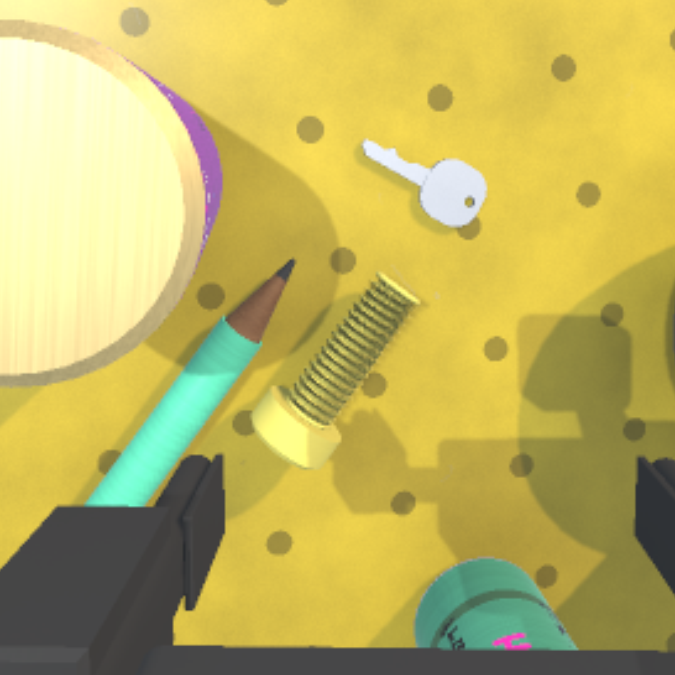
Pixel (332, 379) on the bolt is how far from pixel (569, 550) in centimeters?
13.3

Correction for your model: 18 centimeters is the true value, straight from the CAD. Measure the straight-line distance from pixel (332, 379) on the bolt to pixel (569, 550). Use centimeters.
18

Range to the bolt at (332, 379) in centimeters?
33.6

